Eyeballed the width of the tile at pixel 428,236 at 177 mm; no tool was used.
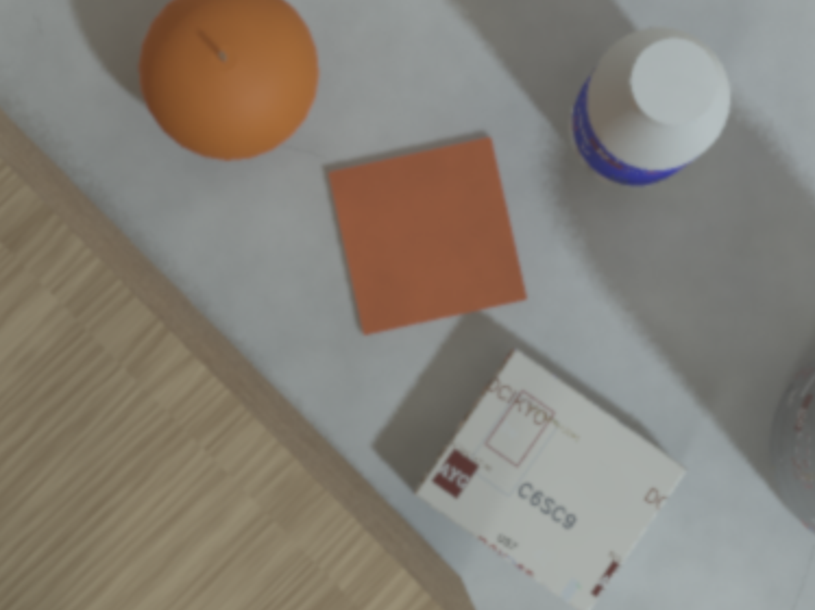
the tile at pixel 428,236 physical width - 65 mm
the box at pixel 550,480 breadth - 82 mm
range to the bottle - 797 mm
